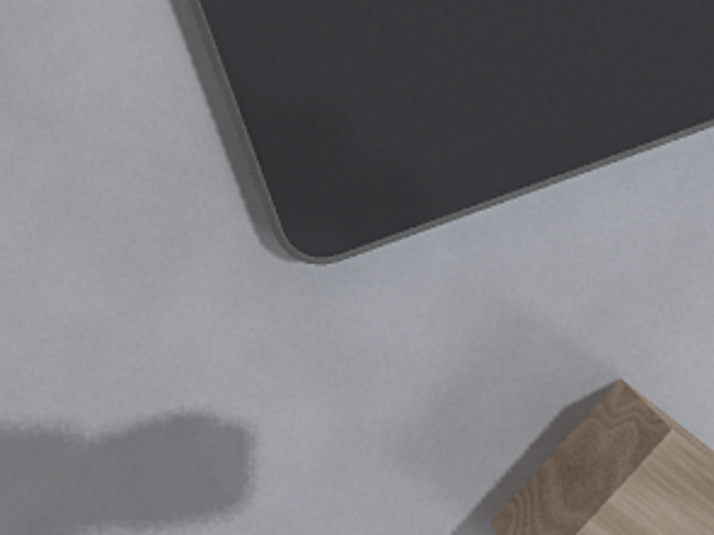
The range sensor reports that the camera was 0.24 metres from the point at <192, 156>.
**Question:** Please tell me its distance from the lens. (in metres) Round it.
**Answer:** 0.24 metres

